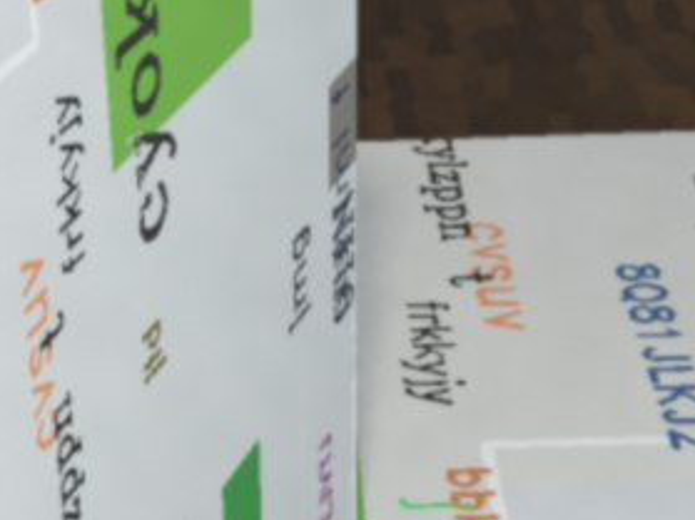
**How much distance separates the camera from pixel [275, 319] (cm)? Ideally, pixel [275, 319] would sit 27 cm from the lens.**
Approx. 39.8 cm

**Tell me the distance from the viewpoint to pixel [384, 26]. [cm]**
Approx. 240.2 cm

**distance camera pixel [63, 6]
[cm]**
Approx. 29.2 cm

